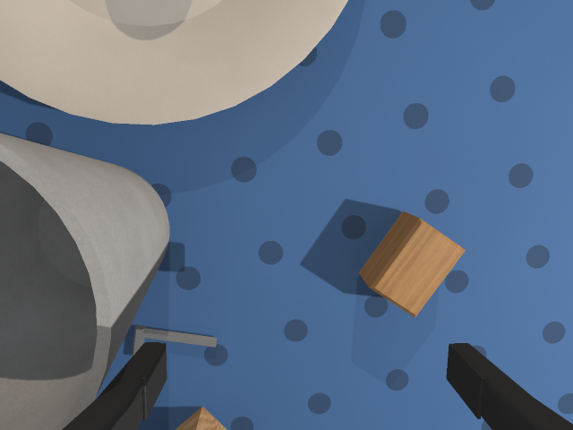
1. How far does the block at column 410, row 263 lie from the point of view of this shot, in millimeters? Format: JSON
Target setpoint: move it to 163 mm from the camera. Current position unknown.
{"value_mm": 165}
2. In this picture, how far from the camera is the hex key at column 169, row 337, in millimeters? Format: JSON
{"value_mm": 187}
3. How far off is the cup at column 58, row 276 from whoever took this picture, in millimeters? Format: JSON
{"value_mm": 178}
